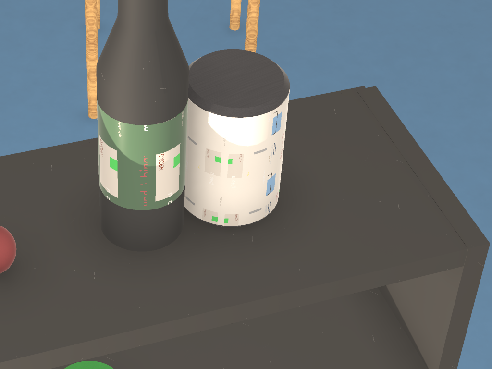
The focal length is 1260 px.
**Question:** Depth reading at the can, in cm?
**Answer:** 84.6 cm.

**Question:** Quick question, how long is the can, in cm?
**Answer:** 12.6 cm.

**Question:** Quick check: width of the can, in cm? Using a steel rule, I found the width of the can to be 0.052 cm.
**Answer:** About 6.8 cm, going by the photo. Is 0.052 cm a typo?

